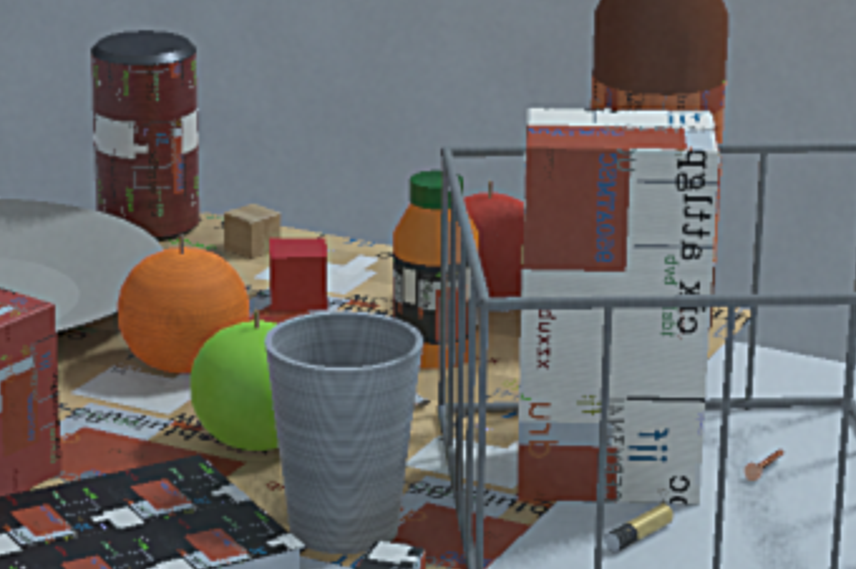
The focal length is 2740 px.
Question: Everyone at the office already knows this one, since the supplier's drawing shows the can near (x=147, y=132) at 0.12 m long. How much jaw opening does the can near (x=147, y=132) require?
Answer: 0.06 m

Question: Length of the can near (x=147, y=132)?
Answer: It's 0.12 m long.

